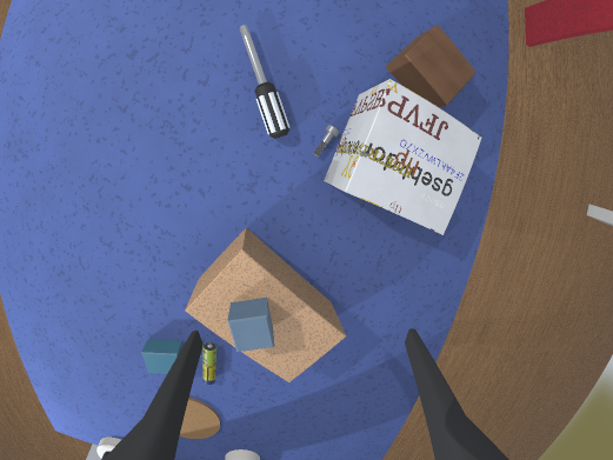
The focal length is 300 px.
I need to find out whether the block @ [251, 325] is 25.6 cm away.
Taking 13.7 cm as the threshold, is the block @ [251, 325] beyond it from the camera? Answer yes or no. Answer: yes
